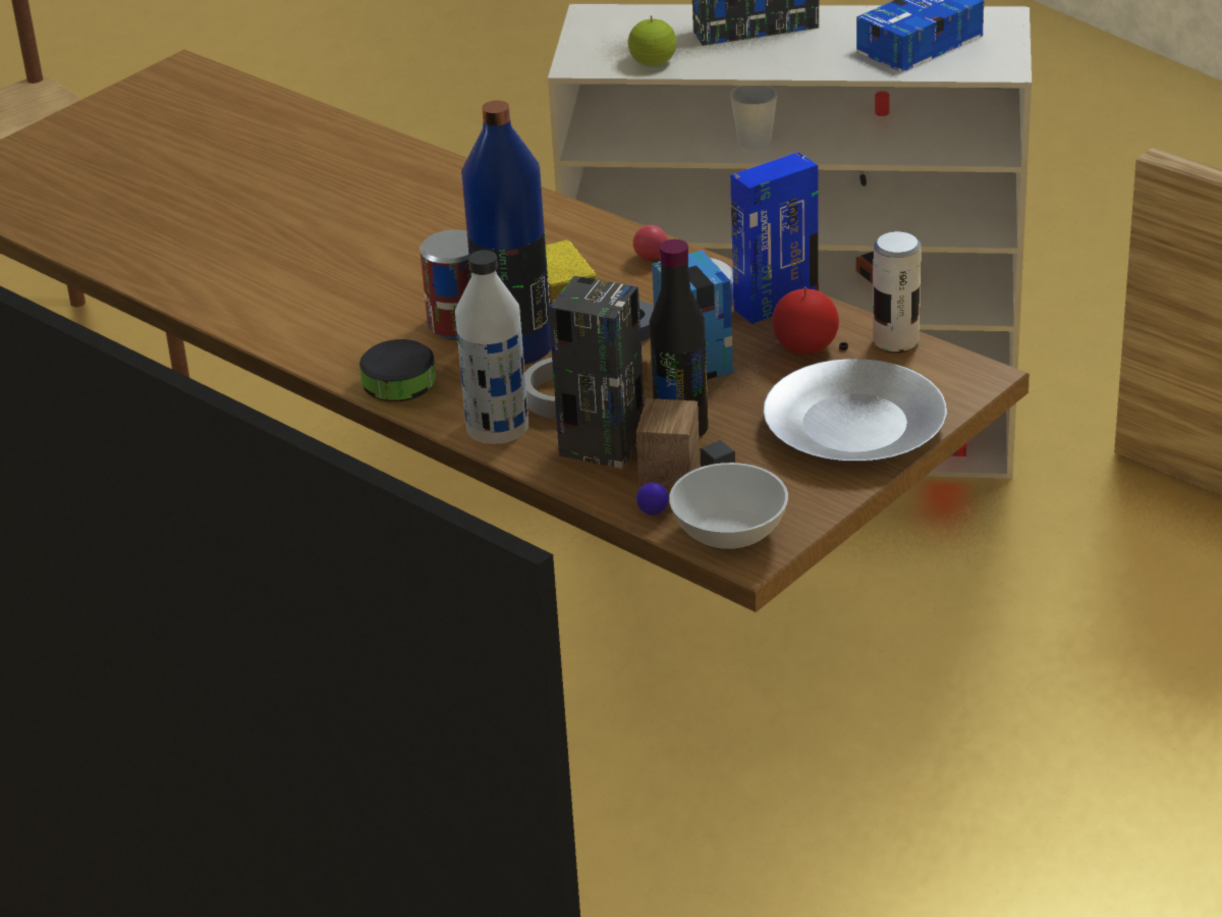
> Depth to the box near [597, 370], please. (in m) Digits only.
2.79
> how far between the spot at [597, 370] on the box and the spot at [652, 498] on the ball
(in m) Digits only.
0.15
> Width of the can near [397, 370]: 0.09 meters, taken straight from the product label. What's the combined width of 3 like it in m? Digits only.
0.27
